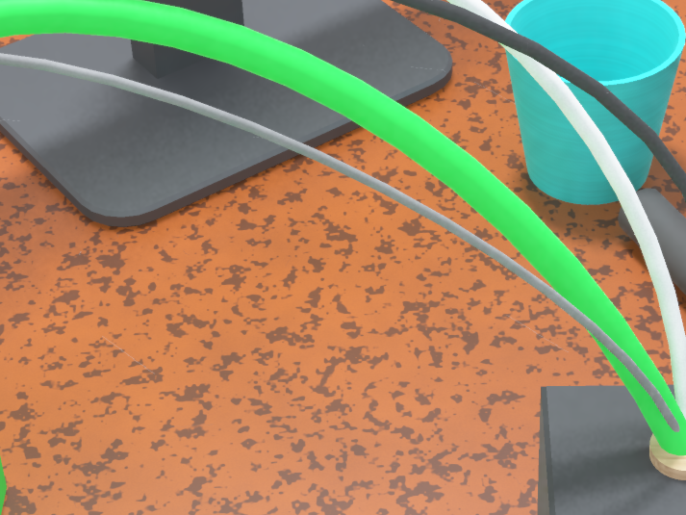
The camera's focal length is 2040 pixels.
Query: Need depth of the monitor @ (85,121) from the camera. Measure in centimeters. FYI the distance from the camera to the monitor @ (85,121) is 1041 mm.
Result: 104.1 cm
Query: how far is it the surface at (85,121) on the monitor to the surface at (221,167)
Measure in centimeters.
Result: about 8.3 cm
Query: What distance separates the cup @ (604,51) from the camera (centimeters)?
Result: about 100.7 cm
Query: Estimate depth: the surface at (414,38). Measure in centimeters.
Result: about 108.7 cm
